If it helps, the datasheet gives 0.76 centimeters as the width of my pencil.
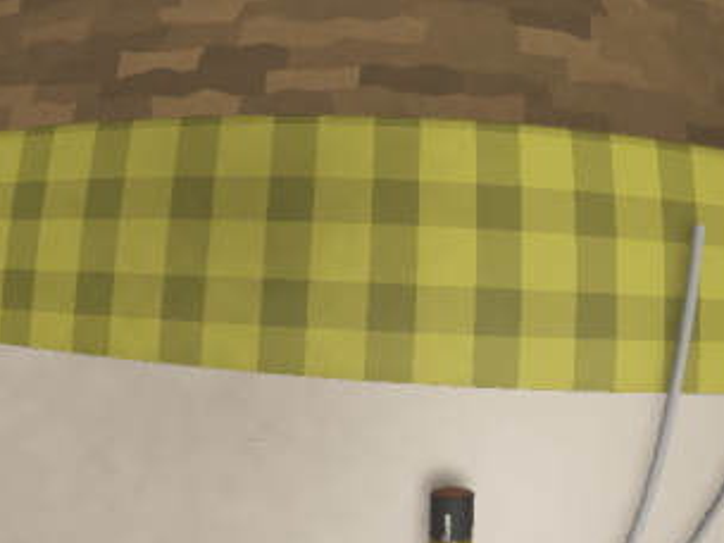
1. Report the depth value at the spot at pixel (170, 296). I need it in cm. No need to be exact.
19 centimeters
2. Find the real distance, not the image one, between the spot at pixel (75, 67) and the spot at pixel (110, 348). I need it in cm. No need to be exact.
111 centimeters
